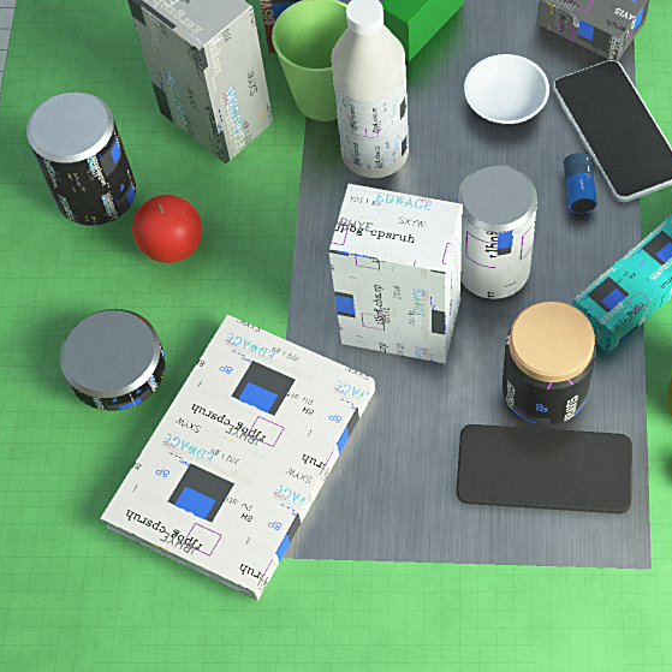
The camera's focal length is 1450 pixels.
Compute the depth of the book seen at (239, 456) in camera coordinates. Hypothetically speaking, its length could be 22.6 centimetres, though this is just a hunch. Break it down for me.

Actual size ~ 20.9 cm
Edges: (178, 562), (297, 346)
Size in pixels = sqrt((297 - 178)**2 + (562 - 346)**2) = 247 px
Depth = focal length * actual size / size in pixels = 1450 * 20.9 / 247 = 122.7 cm
